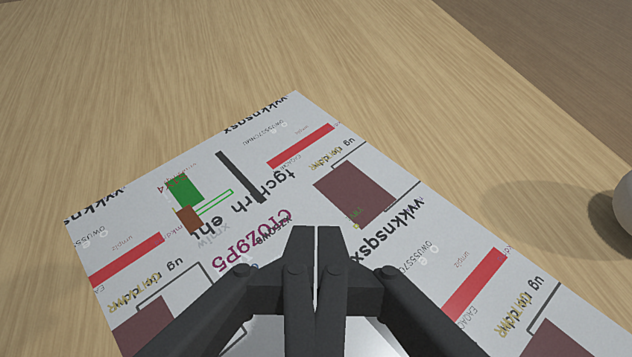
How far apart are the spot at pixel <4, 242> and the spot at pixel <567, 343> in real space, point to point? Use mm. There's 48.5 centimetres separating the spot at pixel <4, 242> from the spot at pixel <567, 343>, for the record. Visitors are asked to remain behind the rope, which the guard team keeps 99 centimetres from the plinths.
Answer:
485
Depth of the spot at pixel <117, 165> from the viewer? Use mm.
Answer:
346
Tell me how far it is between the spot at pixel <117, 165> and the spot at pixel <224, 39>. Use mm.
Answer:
267
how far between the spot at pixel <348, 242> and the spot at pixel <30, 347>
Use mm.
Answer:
261
